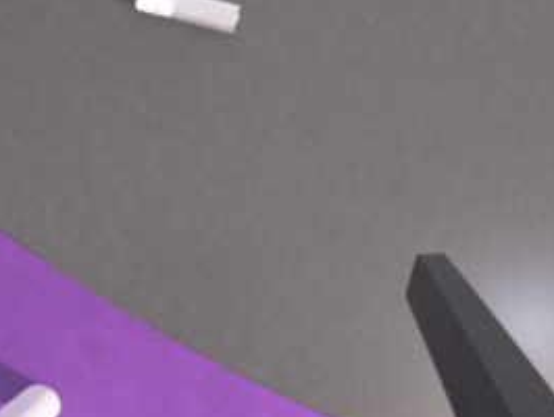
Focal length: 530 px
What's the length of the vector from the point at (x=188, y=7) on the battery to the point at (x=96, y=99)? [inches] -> 3.5
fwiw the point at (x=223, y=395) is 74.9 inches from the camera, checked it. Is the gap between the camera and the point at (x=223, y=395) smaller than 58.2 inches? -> No
